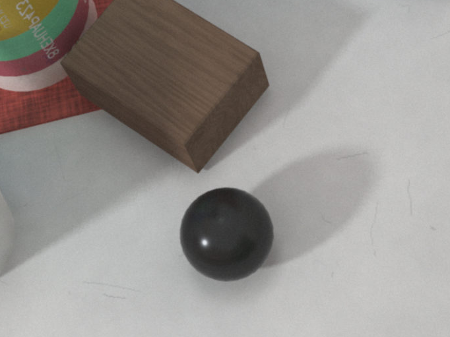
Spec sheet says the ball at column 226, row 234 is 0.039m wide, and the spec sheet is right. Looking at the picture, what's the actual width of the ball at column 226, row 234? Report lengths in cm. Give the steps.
True size = 3.9 cm, as given
Answer: 3.9 cm
